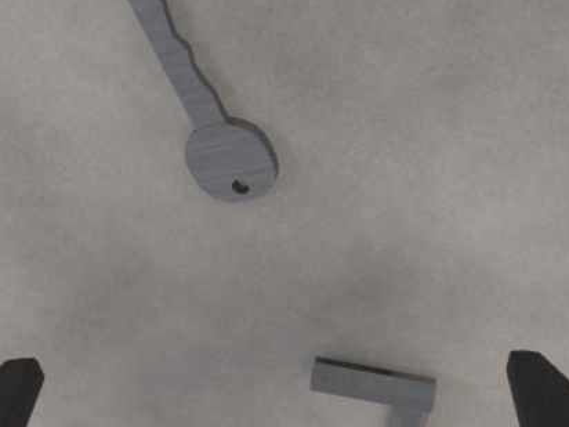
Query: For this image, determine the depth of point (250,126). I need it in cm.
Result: 15.2
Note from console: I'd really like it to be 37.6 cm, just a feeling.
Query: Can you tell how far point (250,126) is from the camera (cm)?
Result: 15.2
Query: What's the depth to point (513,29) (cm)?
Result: 12.7
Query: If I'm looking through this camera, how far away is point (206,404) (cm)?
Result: 22
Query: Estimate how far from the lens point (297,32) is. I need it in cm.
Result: 13.8
